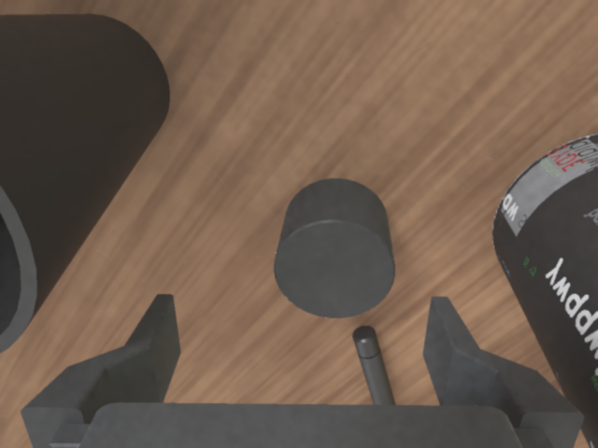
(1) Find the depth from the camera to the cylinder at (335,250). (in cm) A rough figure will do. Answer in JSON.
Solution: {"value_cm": 16}
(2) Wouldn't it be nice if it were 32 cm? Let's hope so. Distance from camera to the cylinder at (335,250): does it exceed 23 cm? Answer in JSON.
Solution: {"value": false}
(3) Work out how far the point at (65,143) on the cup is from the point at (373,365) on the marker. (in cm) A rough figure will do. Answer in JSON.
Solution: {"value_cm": 17}
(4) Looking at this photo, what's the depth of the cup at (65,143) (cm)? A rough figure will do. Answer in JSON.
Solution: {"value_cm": 10}
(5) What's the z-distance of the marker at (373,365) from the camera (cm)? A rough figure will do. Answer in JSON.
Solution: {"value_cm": 22}
